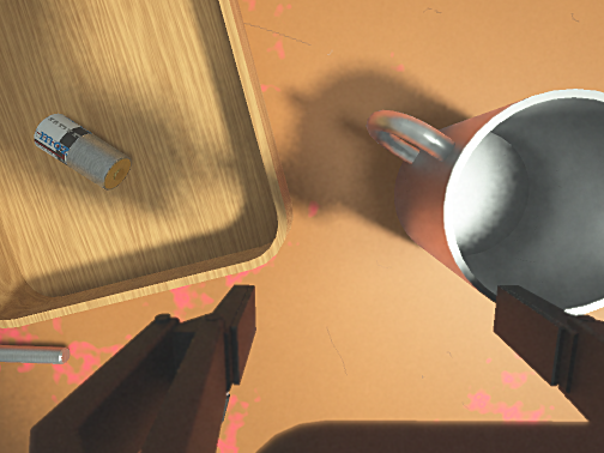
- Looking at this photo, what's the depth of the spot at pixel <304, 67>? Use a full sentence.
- Seen from the camera, the spot at pixel <304, 67> lies at a depth of 240 mm.
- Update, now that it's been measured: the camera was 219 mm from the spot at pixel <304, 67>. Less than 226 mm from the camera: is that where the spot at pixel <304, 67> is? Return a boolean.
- true
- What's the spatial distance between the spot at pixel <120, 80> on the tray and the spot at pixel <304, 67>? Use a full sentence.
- The 3D distance between the spot at pixel <120, 80> on the tray and the spot at pixel <304, 67> comes to 111 mm.
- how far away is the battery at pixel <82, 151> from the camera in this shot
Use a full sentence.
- The scene depth at the battery at pixel <82, 151> is 207 mm.
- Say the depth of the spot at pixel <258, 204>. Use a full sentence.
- The scene depth at the spot at pixel <258, 204> is 230 mm.
